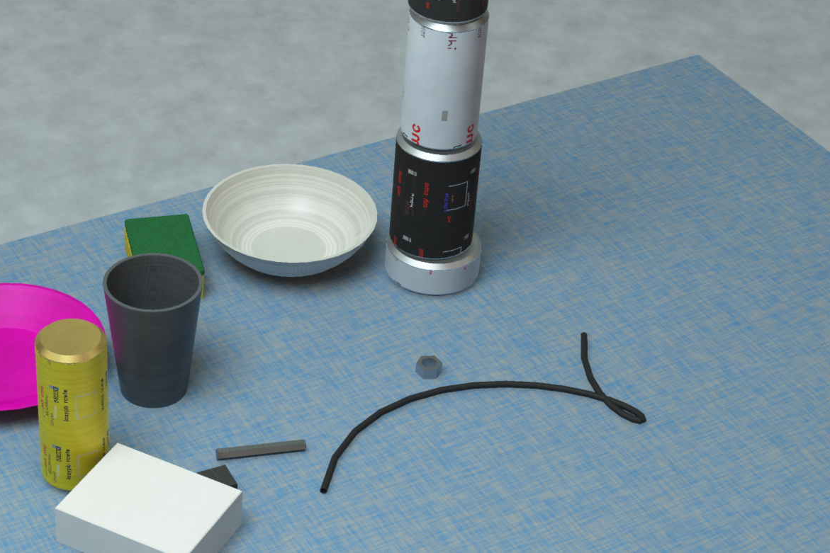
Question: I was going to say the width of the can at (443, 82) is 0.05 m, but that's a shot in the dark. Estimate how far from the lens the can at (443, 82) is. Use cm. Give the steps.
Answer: Real size ≈ 6.4 cm
Edges: (405, 76), (482, 81)
Apparent size = √((482 - 405)² + (81 - 76)²) = 77 px
Focal length ≈ 2080 px
Distance = focal length · real size / apparent size = 2080 · 6.4 / 77 = 172.9 cm
